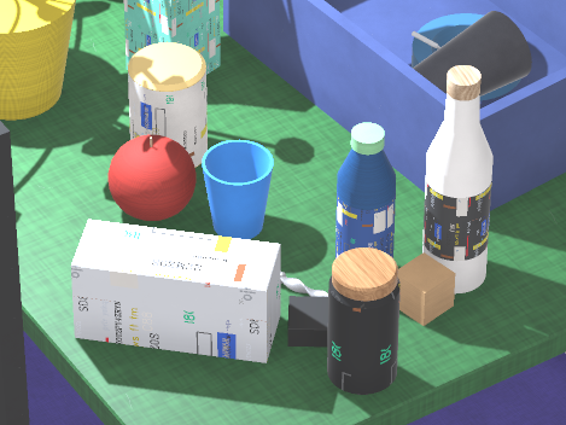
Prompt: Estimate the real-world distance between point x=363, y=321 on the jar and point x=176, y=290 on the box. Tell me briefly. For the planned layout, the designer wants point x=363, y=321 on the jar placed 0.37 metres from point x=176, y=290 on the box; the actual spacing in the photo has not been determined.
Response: The distance is about 0.18 metres.

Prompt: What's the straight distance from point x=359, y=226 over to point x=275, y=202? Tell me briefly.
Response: Straight line: 0.17 metres.

